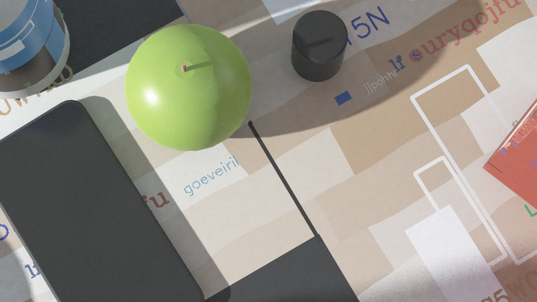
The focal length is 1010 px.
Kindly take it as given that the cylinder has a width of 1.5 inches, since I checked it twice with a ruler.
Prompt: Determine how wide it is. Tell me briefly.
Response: No need to estimate: it's 1.5 inches.

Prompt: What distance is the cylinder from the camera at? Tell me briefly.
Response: The camera is 28.1 inches from the cylinder.

